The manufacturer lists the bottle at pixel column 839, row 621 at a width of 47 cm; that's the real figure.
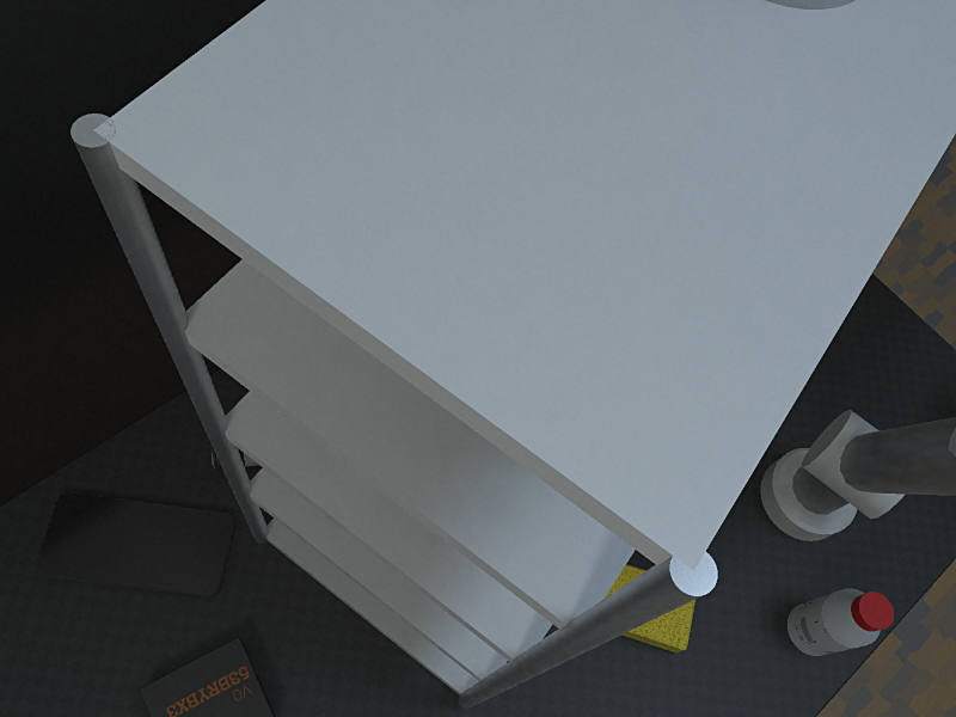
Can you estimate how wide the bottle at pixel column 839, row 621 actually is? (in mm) About 47 mm, going by the photo. Is 47 cm a typo?
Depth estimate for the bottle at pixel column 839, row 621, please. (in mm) About 714 mm.
